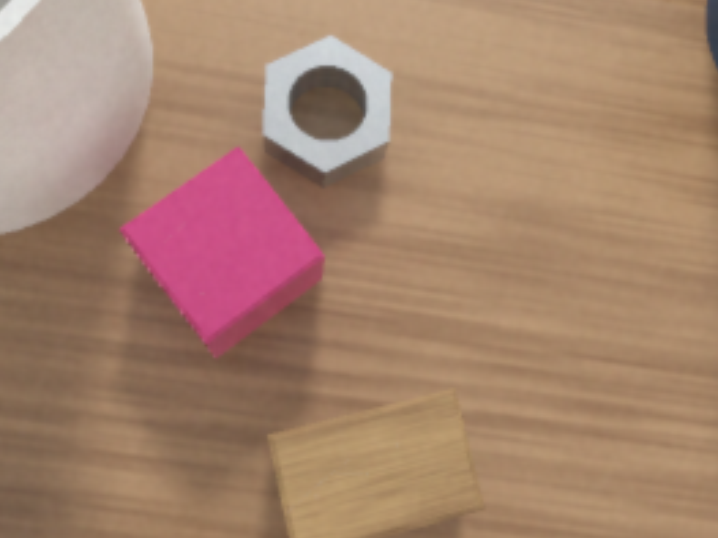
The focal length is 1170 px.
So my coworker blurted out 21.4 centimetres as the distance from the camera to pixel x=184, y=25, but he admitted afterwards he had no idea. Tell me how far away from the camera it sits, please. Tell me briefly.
About 25.7 centimetres from the camera.

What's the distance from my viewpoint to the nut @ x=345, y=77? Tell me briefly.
24.8 centimetres, roughly.

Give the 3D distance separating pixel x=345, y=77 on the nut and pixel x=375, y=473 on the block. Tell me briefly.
Close to 8.5 centimetres.

